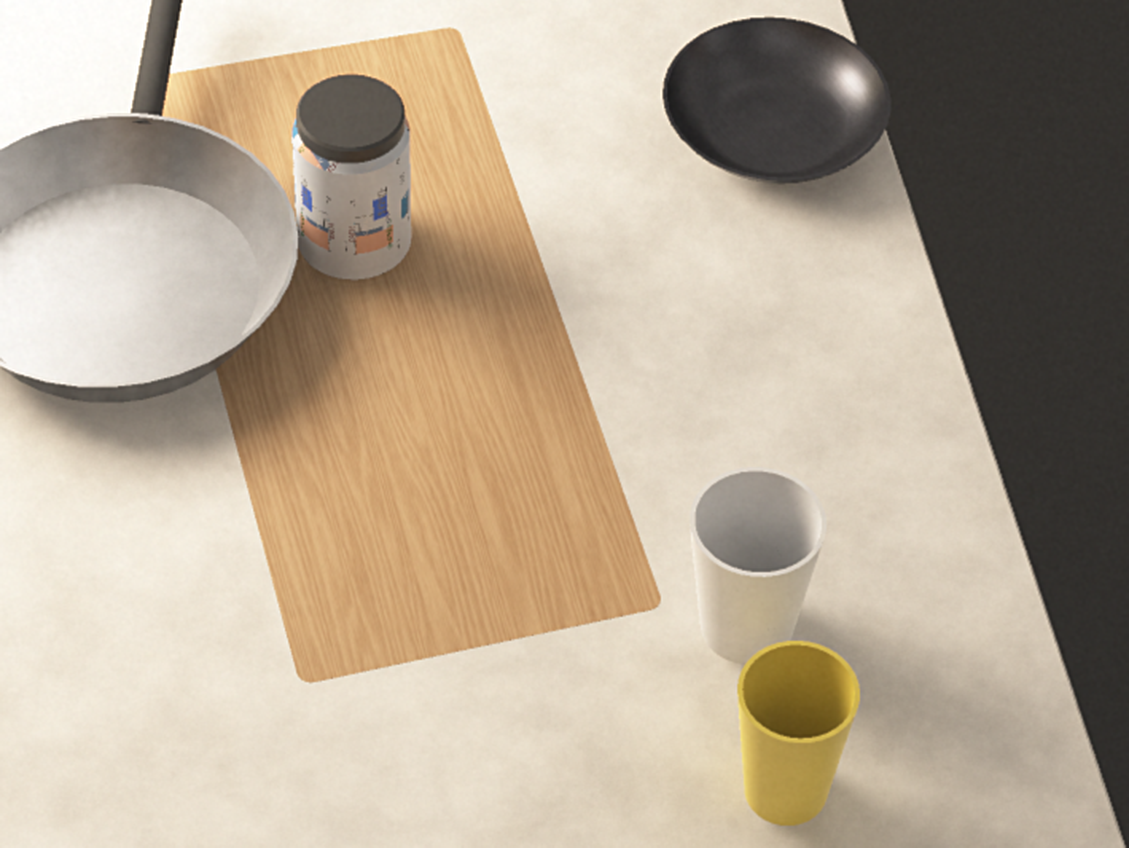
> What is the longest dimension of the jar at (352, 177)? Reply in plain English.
close to 0.14m
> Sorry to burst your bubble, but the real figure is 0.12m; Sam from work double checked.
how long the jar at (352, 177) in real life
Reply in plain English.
It's 0.12m long.
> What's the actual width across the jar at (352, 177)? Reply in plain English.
0.06m wide.
